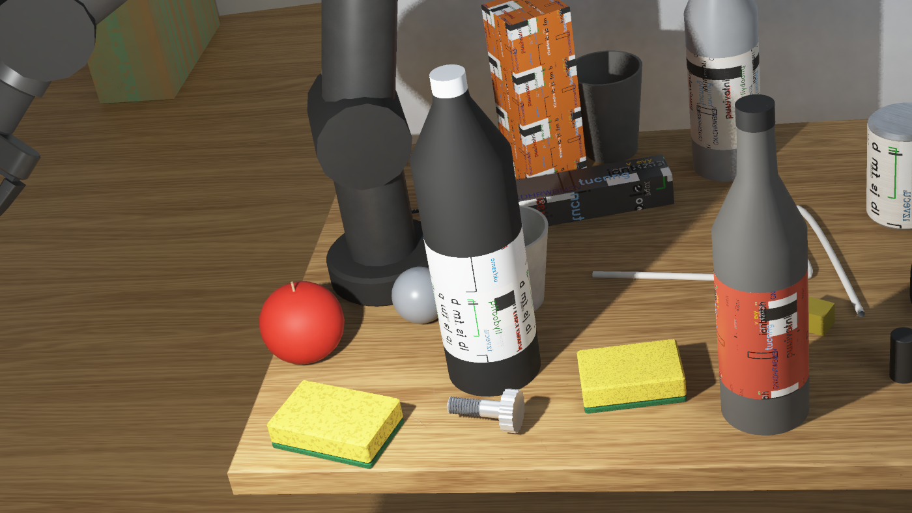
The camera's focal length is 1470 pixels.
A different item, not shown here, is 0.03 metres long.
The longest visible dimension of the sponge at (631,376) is 0.09 metres.
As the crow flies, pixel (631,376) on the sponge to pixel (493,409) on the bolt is 0.13 metres.
